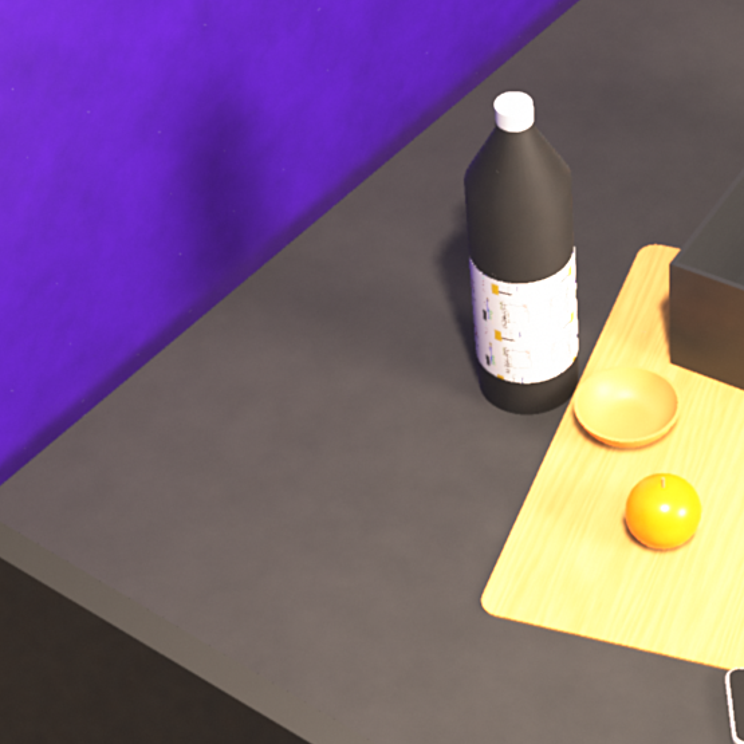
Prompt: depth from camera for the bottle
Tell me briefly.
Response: 224 cm from the camera.

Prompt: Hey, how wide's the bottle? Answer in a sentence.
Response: It measures about 9 cm.

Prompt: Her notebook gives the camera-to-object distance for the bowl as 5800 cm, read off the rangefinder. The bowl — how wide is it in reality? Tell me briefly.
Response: Approximately 9 cm.

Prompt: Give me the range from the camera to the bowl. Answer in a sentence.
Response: 5800 cm can't be right. It looks like about 237 cm.

